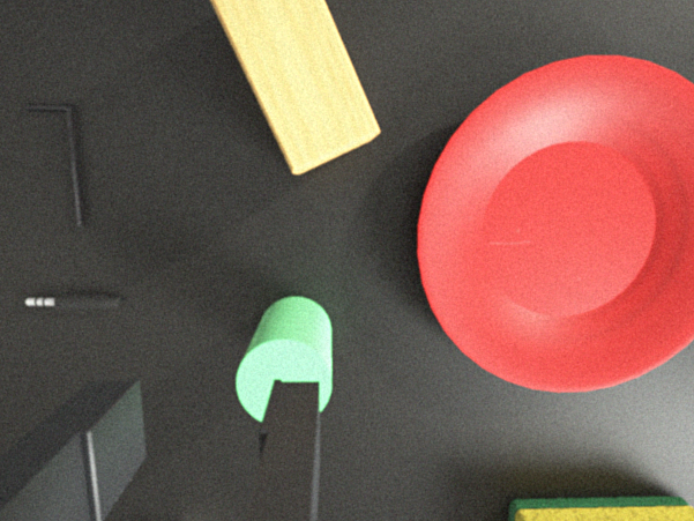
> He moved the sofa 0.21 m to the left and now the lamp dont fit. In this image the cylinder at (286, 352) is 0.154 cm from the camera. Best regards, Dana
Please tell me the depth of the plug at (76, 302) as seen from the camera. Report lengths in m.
0.196 m
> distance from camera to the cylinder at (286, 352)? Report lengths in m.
0.154 cm can't be right. It looks like about 0.154 m.
